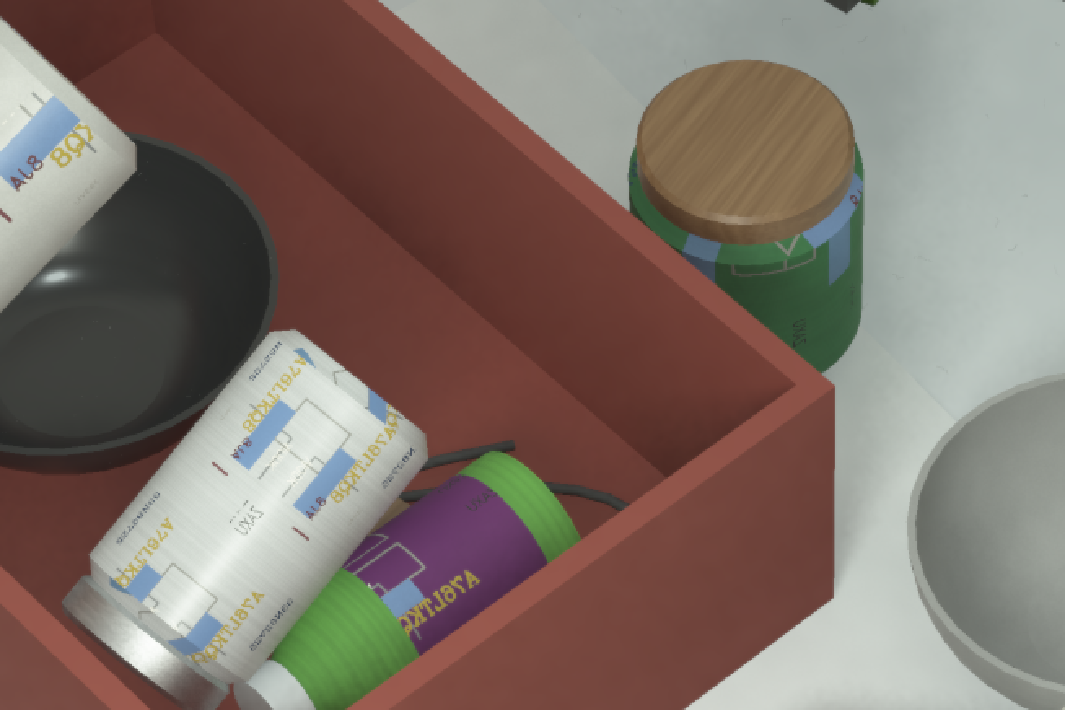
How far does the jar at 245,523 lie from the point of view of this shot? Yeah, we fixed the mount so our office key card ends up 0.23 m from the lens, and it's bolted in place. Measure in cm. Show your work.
True size ≈ 12.2 cm
Edge pixels: (127, 668), (360, 381)
Apparent size = √((360 - 127)² + (668 - 381)²) = 370 px
Focal length ≈ 5190 px
Depth = focal length · true size / apparent size = 5190 · 12.2 / 370 = 171.1 cm
